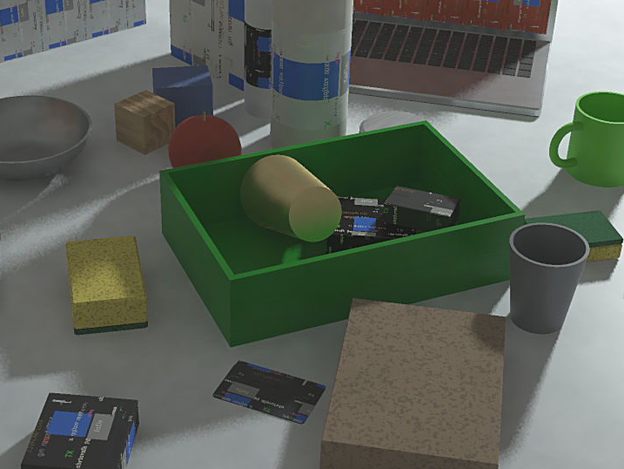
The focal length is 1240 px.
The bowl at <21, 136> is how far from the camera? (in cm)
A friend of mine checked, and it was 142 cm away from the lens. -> 142 cm
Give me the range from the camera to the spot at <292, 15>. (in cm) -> 131.9 cm
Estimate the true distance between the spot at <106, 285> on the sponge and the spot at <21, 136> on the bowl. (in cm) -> 35.4 cm
